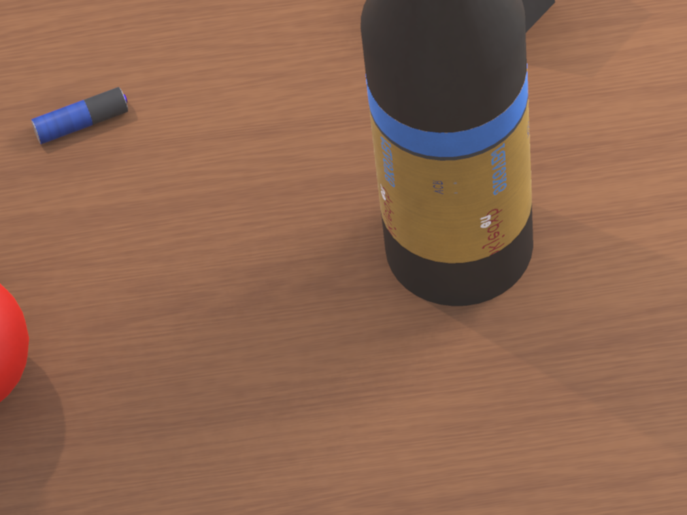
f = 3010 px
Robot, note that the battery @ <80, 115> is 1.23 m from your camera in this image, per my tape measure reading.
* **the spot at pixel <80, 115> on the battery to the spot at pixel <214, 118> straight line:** 0.06 m
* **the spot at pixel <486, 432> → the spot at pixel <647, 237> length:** 0.11 m
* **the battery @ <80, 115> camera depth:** 1.23 m
